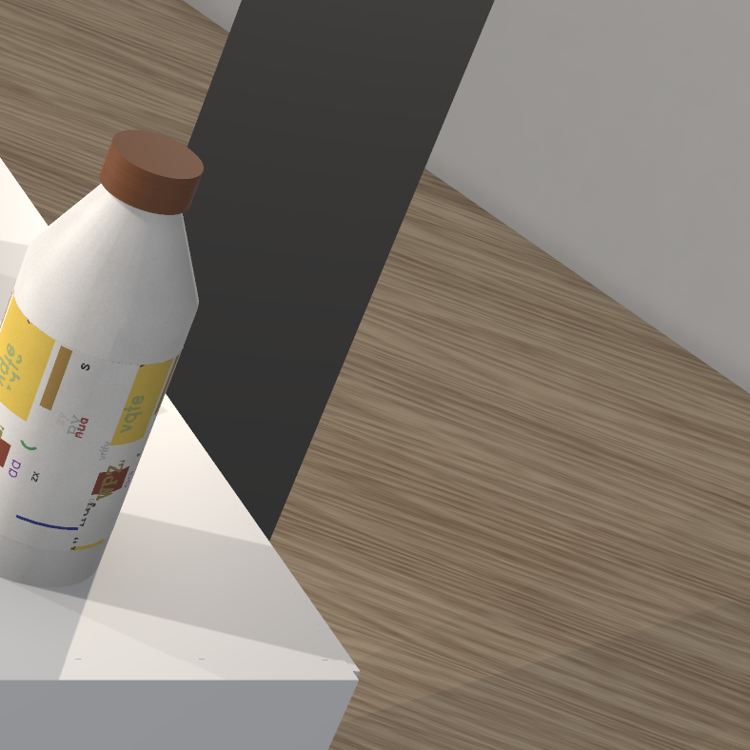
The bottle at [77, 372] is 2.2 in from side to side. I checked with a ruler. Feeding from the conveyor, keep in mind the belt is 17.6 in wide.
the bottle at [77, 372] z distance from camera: 36.9 in
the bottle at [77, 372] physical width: 2.2 in
